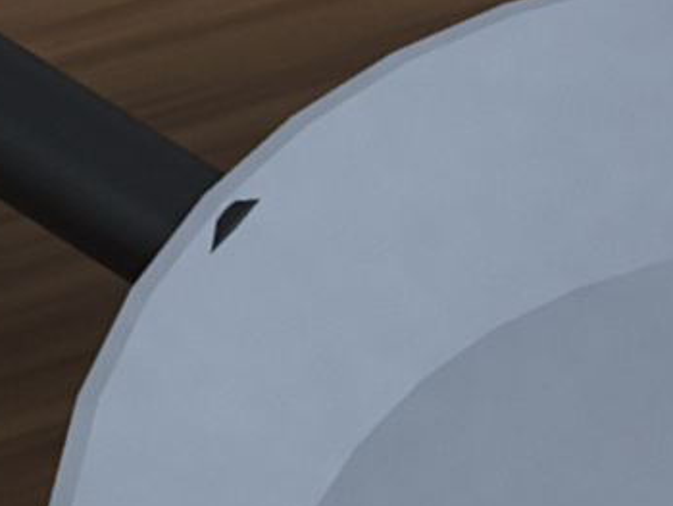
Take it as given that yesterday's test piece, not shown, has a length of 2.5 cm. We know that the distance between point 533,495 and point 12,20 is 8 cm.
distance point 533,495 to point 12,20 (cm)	8
